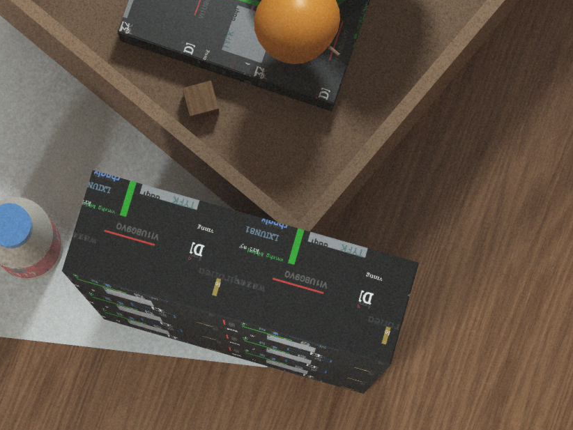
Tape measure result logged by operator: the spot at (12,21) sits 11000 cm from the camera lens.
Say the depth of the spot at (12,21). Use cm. 11000 cm can't be right. It looks like about 144.1 cm.
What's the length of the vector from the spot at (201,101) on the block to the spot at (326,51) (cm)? about 10.1 cm
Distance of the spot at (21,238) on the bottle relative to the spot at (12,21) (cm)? about 20.2 cm
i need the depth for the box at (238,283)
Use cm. about 113.1 cm
